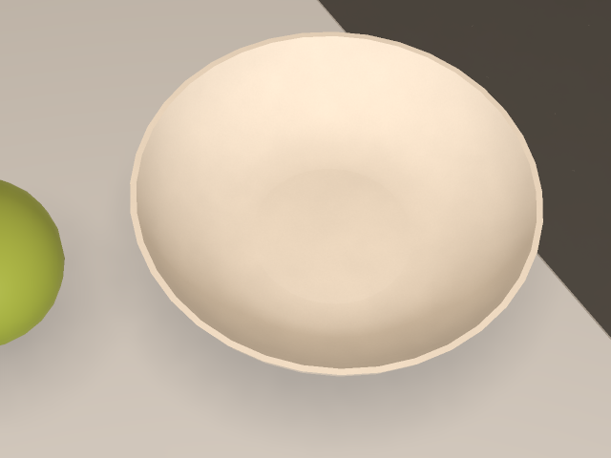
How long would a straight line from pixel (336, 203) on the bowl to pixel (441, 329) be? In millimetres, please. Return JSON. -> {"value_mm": 95}
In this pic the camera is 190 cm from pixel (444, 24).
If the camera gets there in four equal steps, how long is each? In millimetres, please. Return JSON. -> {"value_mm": 475}
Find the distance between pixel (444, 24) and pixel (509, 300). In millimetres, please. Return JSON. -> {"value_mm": 1401}
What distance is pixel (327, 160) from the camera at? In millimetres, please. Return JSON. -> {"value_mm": 638}
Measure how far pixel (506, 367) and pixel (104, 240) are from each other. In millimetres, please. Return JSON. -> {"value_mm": 209}
